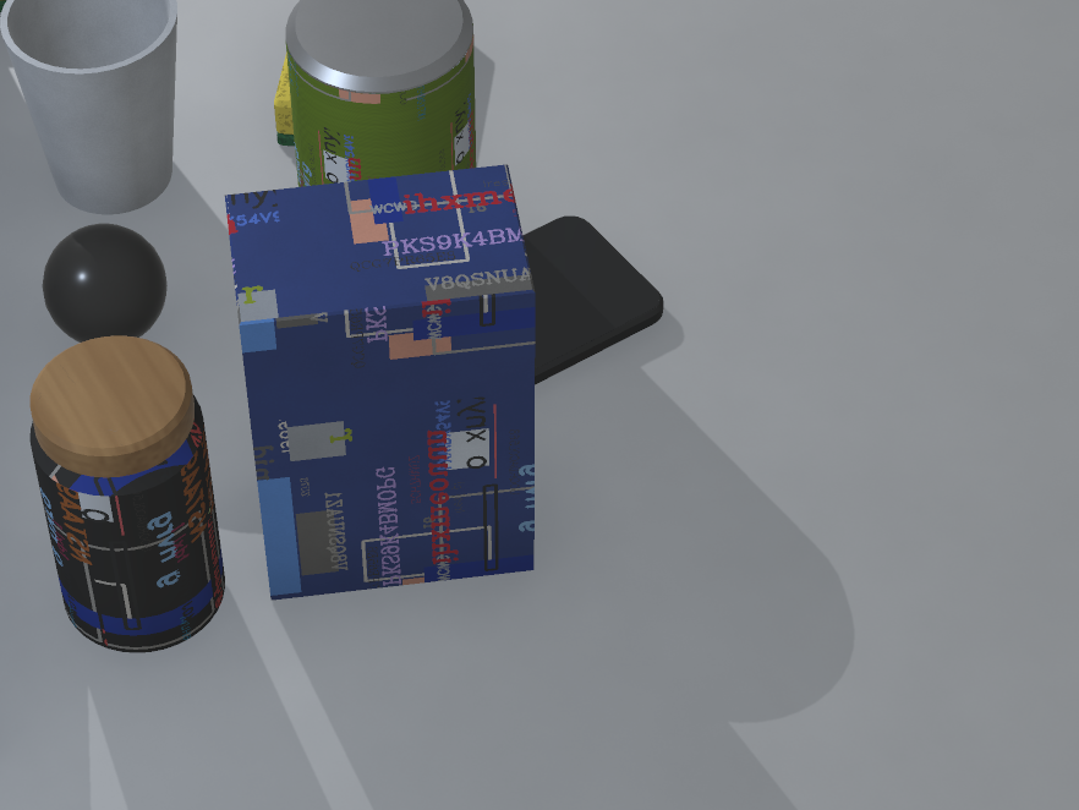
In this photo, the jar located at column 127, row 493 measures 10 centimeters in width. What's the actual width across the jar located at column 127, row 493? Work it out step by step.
True size = 10.0 cm (from the question)
No estimate is needed, so the answer is 10.0 cm.
